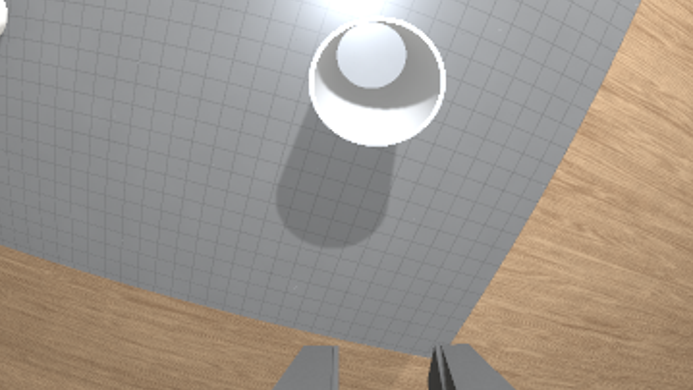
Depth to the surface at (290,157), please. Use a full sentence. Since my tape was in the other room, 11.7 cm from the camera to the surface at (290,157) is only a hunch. The camera depth at the surface at (290,157) is 43.6 cm.
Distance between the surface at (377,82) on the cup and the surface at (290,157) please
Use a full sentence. The Euclidean distance from the surface at (377,82) on the cup to the surface at (290,157) measures 10.6 cm.
